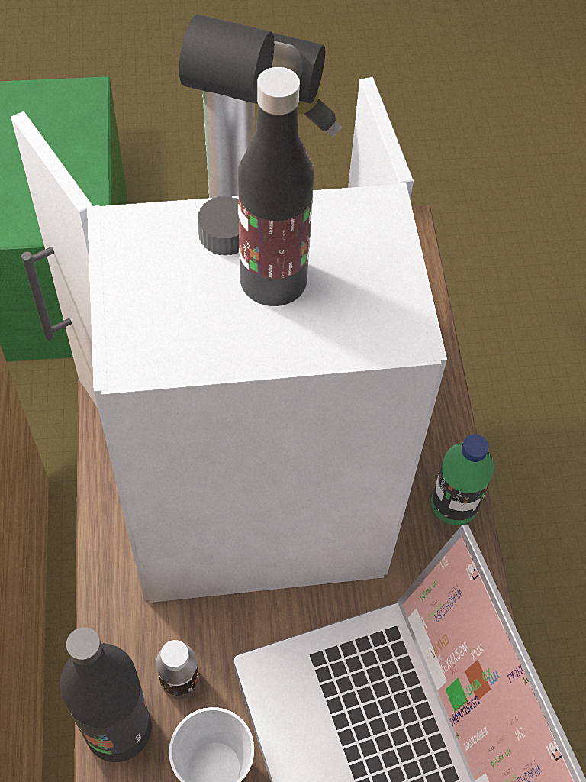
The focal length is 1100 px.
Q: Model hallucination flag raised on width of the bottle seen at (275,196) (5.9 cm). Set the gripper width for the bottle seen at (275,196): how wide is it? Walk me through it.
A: Distance from the camera ~ 85.1 cm
Edges: (238, 186), (313, 186)
Size in the image = 313 - 238 = 75 px
True size = distance from the camera * size in the image / focal length = 85.1 * 75 / 1100 = 5.8 cm
